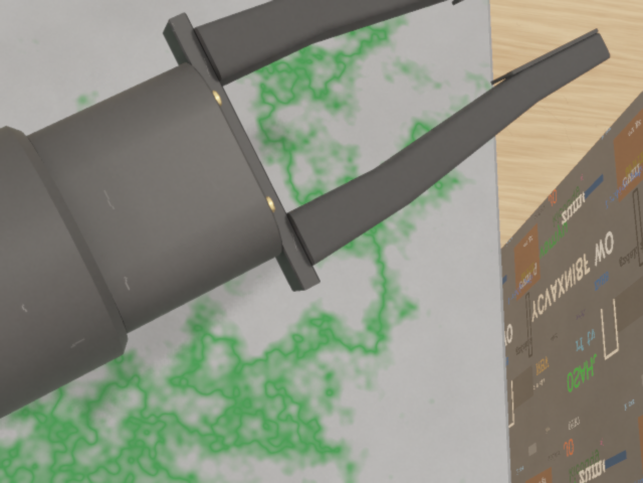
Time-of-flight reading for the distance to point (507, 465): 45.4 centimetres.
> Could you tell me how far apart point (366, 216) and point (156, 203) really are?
5.6 centimetres
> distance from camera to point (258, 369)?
44.8 centimetres
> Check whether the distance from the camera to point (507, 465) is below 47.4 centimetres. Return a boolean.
True
